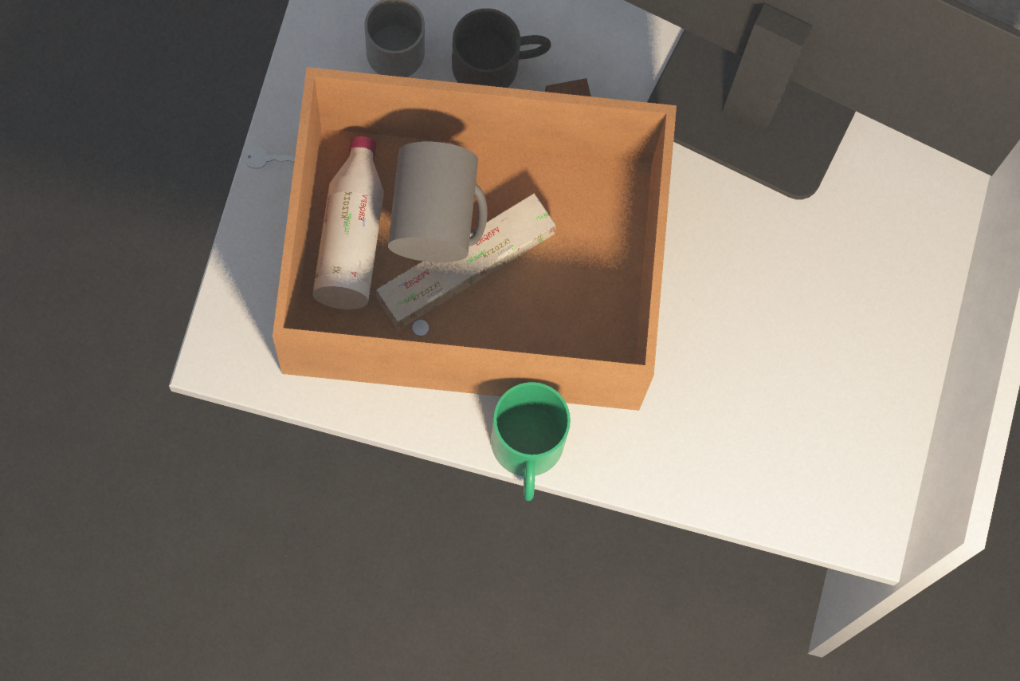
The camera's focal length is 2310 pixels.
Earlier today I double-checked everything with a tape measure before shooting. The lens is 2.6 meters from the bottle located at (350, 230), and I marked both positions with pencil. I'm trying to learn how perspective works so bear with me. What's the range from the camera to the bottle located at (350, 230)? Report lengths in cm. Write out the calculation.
Distance ~ 260.0 cm (from the question)
No estimate is needed, so the answer is 260.0 cm.
